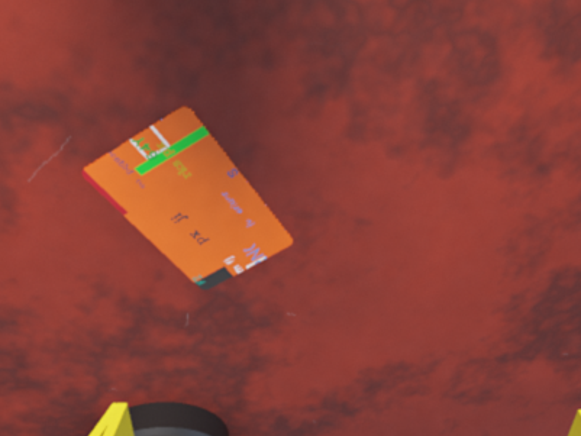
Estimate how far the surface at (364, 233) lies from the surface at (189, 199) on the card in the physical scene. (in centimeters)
8.7 cm
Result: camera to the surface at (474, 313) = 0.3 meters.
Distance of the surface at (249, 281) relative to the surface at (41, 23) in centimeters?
14.5 cm
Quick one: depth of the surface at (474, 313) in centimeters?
30 cm
